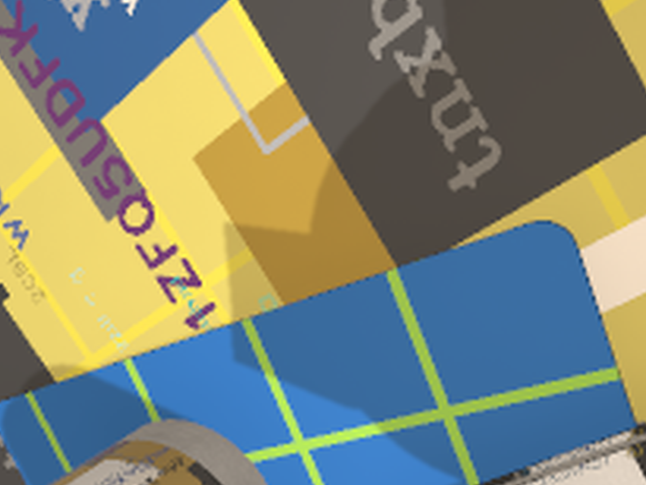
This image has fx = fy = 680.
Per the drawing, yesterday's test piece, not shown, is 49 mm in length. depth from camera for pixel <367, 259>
~184 mm

